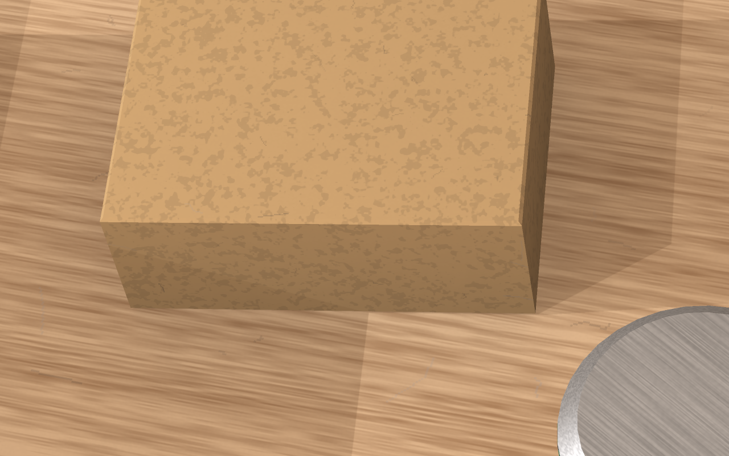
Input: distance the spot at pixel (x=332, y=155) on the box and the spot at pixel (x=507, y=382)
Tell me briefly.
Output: Just about 6.8 centimetres.
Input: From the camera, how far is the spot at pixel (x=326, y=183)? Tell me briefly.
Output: The camera is 70.8 centimetres from the spot at pixel (x=326, y=183).
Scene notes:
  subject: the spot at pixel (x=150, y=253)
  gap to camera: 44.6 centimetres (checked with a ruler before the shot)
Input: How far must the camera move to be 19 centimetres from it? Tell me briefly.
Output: That would be 25.6 centimetres.
